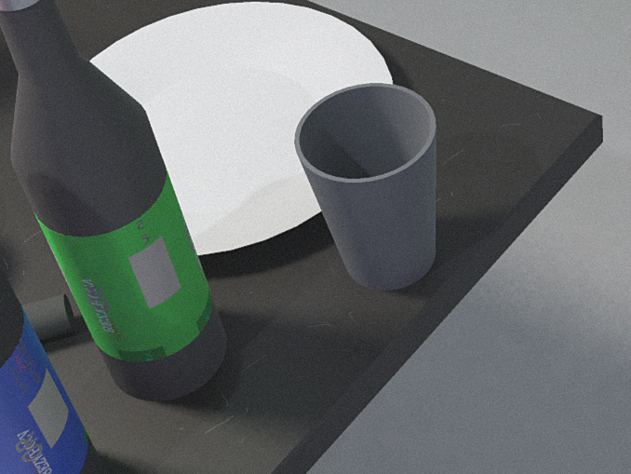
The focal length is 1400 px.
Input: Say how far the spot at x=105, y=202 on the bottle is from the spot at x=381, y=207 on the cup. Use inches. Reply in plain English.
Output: The distance is about 6.7 inches.
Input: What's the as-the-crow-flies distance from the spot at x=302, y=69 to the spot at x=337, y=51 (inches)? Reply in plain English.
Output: Roughly 1.1 inches.
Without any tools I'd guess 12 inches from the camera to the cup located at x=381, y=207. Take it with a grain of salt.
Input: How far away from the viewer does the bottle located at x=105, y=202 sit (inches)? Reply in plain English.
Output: It's roughly 28.8 inches from the lens.
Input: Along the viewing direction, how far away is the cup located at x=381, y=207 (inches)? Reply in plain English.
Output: Estimated at 32.1 inches.
